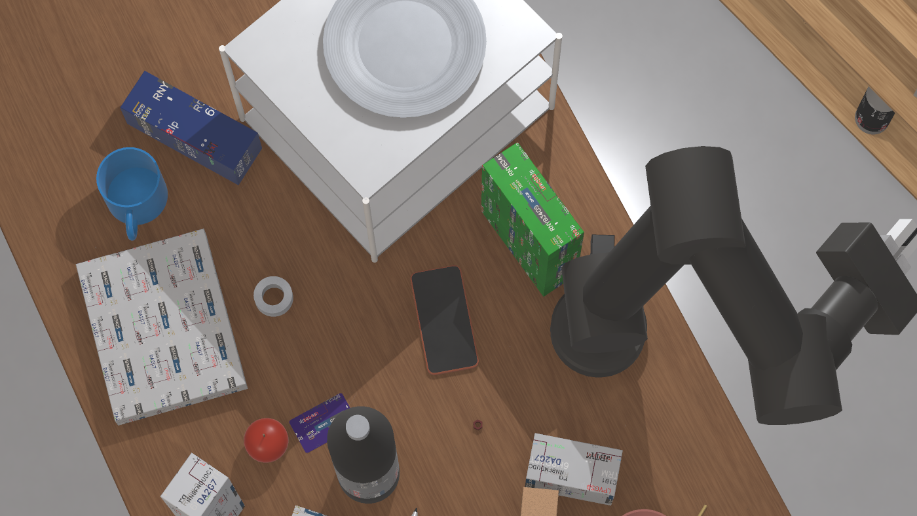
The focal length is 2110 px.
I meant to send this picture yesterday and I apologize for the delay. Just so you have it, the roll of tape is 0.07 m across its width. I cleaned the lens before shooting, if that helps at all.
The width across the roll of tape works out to 0.07 m.
